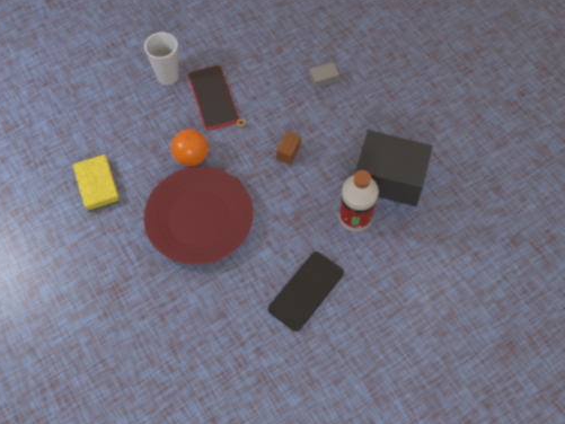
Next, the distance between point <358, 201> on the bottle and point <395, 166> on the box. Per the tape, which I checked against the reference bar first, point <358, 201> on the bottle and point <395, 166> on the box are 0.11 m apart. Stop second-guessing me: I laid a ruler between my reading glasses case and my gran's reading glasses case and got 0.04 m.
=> 0.11 m
